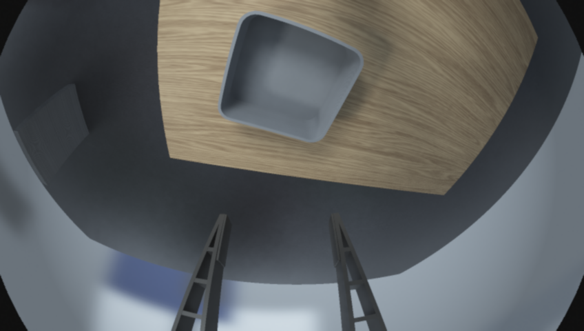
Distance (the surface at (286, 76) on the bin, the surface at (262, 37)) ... 84 mm
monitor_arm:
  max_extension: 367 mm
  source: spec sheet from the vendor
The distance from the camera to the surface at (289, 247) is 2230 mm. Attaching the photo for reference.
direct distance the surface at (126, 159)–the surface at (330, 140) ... 1633 mm
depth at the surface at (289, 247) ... 2230 mm
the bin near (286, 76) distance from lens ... 308 mm
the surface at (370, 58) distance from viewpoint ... 285 mm
